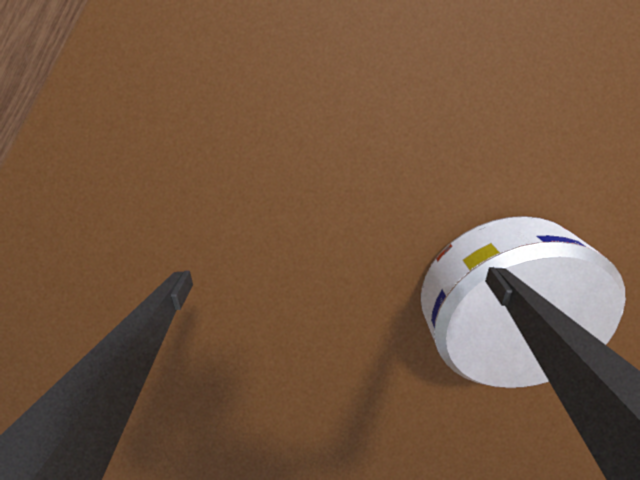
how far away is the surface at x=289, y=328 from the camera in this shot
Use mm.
207 millimeters
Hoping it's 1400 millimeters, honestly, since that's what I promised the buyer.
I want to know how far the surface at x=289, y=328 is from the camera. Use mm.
207 millimeters
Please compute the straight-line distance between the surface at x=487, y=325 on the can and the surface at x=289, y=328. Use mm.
106 millimeters
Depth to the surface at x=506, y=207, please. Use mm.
171 millimeters
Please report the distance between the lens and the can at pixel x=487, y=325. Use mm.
160 millimeters
